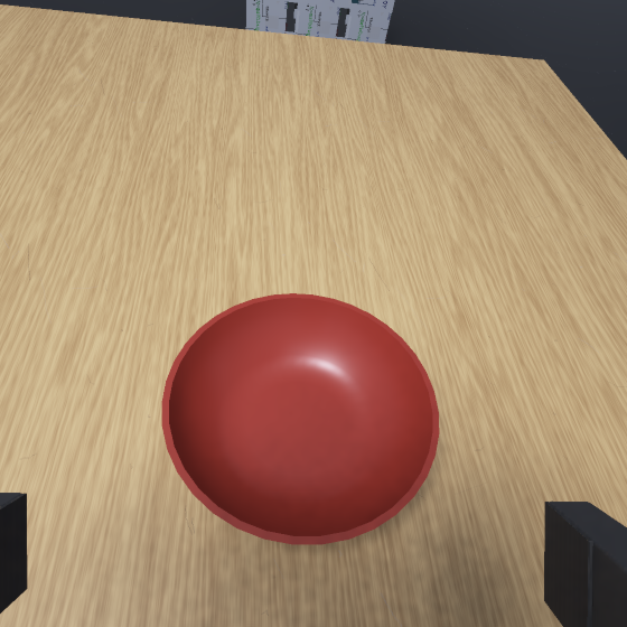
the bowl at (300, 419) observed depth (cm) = 24.3
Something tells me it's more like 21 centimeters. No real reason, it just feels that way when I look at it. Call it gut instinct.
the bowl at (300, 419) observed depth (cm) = 24.3
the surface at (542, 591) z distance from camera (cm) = 21
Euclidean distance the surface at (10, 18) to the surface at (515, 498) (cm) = 62.4
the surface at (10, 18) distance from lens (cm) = 49.3
